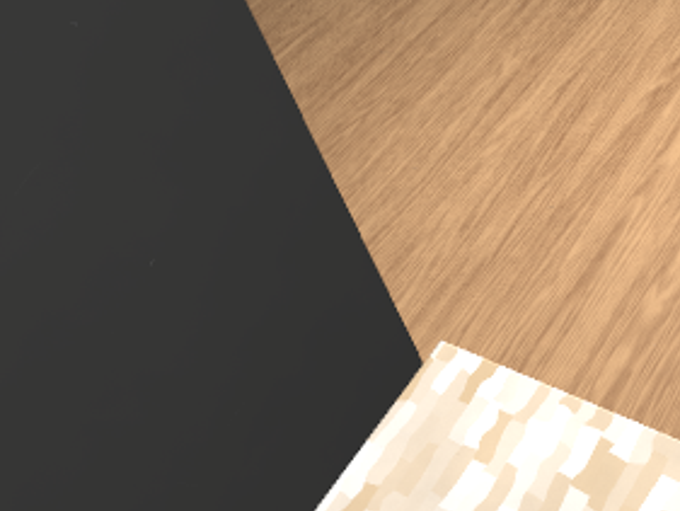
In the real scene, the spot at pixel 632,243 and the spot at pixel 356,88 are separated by 33 in, point to point.
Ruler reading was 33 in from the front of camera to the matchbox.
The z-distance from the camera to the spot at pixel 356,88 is 73 in.
